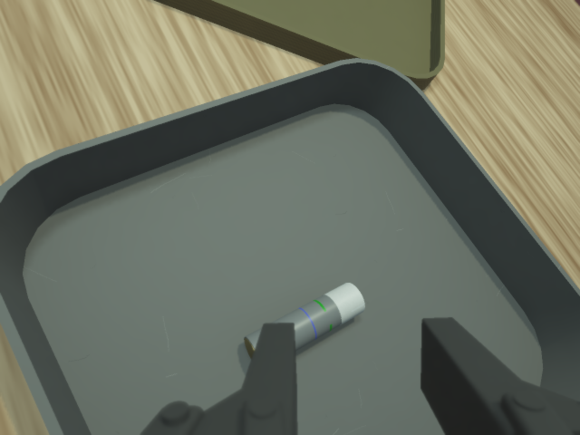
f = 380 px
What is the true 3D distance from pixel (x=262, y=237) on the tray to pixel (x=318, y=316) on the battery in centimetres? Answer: 6 centimeters
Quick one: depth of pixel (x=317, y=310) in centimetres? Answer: 20 centimeters
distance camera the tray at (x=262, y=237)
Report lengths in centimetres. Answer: 22 centimeters
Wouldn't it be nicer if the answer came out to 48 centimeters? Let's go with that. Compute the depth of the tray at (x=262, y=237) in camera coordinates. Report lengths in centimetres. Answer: 22 centimeters
